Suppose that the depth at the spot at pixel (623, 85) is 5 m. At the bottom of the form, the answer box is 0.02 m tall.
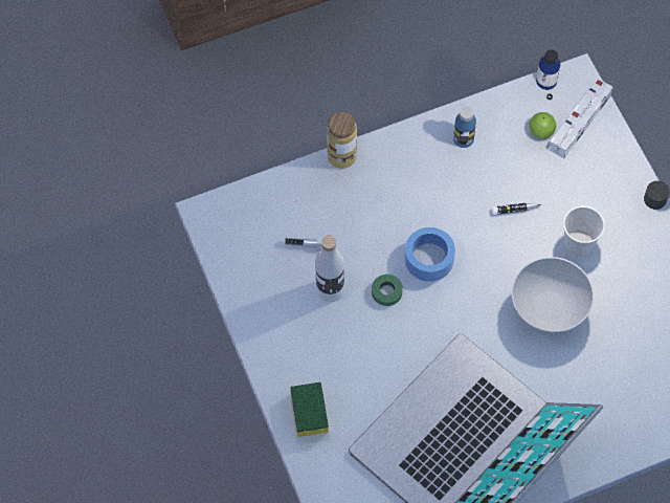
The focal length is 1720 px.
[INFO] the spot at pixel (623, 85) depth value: 5 m.
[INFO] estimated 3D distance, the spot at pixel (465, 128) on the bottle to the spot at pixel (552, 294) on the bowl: 0.42 m.
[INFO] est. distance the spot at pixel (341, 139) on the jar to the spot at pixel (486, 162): 0.35 m.
